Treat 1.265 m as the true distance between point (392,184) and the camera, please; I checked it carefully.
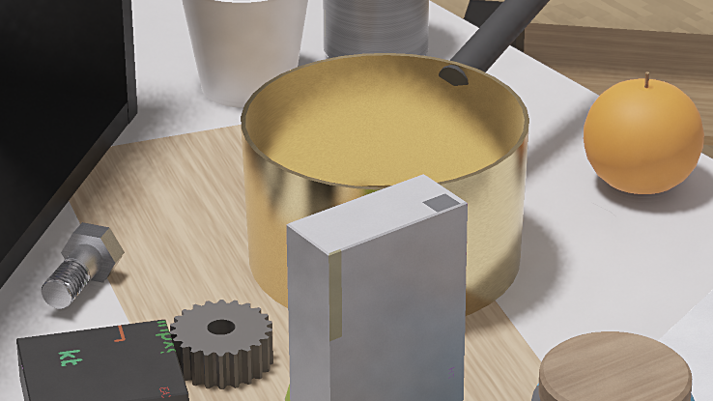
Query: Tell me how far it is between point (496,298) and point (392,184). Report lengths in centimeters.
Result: 11.6
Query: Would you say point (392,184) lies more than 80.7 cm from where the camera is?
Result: yes
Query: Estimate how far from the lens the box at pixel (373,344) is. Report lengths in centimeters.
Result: 96.7
